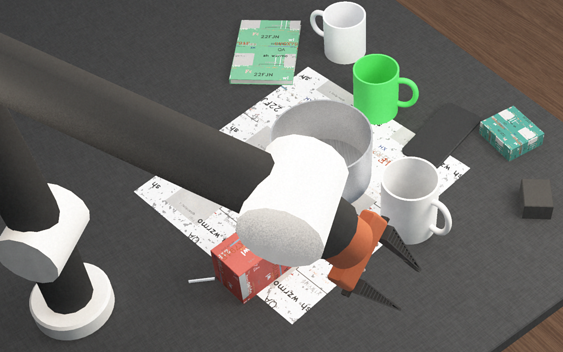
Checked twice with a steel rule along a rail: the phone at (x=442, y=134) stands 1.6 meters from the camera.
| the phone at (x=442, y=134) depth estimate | 1.6 meters |
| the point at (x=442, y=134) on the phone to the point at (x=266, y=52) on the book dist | 0.39 meters |
